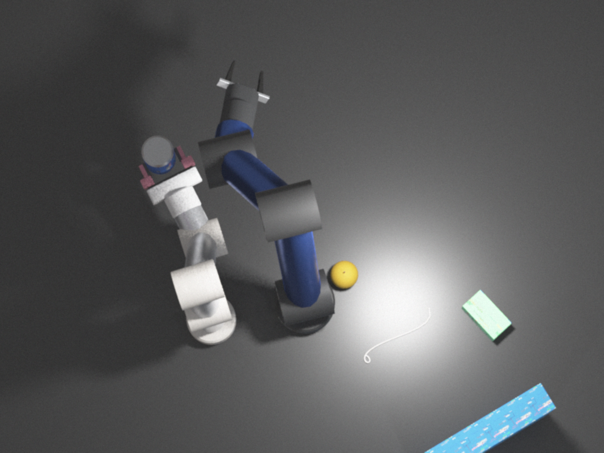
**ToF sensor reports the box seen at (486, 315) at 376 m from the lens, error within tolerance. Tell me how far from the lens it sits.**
About 376 centimetres, going by the photo. Is 376 m a typo?

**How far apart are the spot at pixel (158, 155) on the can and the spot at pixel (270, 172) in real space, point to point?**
34 centimetres

